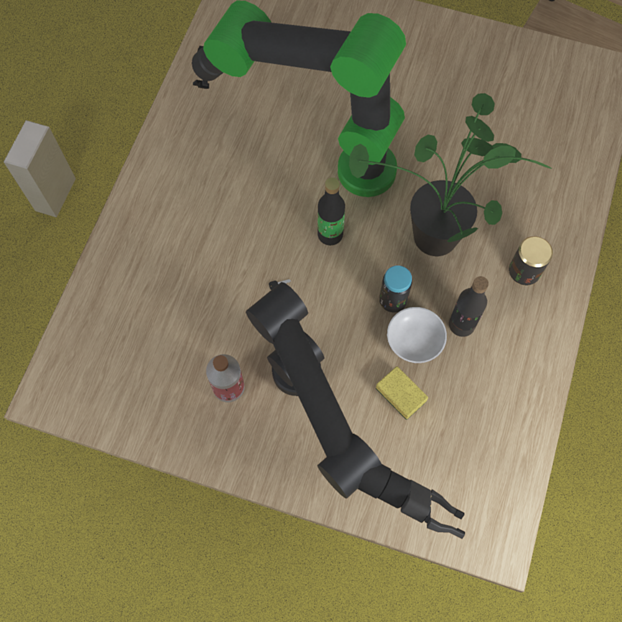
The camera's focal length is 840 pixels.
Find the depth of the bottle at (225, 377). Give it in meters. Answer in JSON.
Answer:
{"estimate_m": 1.69}
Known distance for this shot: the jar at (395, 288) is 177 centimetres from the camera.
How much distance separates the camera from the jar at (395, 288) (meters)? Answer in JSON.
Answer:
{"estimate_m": 1.77}
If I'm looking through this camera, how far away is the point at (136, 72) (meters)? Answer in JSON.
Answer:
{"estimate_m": 3.12}
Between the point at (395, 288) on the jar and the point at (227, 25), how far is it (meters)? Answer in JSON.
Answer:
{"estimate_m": 0.65}
